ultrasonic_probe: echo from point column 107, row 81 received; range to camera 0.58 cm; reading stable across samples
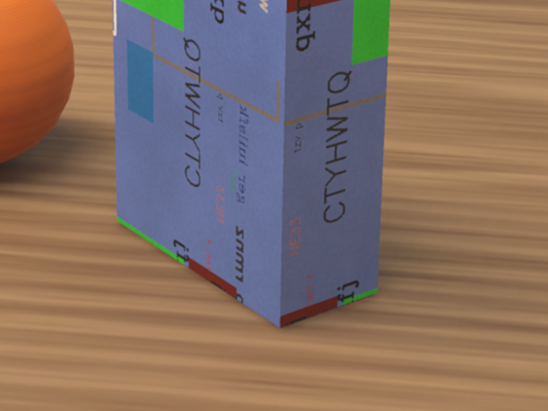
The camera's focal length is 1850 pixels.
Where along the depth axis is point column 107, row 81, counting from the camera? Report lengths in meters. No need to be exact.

About 0.58 m, going by the photo. Is 0.58 cm a typo?

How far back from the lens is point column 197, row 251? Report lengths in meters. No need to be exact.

0.46 m

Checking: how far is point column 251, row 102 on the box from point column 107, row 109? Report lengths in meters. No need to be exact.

0.14 m

